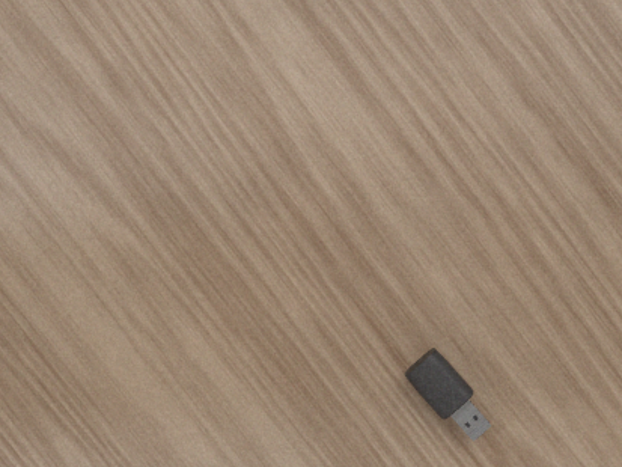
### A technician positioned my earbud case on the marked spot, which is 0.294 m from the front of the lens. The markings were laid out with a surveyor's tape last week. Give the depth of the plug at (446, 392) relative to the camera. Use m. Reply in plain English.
Close to 0.248 m.

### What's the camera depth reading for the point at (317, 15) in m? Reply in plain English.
About 0.263 m.

